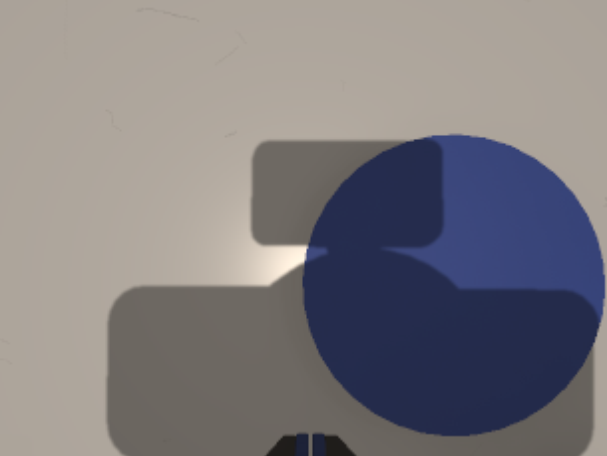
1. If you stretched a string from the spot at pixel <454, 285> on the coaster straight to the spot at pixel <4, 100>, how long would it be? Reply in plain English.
15.5 cm or so.
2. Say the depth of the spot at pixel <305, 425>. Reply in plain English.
The camera is 14.1 cm from the spot at pixel <305, 425>.
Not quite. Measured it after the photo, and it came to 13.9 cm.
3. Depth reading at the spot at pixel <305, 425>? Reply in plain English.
The camera is 13.9 cm from the spot at pixel <305, 425>.
